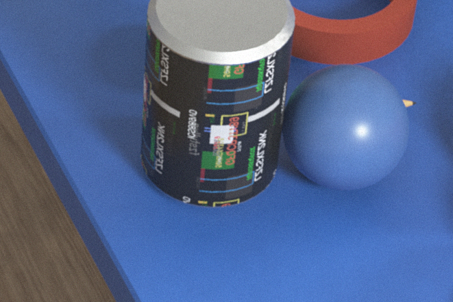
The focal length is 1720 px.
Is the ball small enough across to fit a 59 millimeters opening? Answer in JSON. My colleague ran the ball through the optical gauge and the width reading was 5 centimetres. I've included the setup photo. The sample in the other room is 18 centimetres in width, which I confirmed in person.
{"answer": true}
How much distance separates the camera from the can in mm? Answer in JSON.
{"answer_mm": 650}
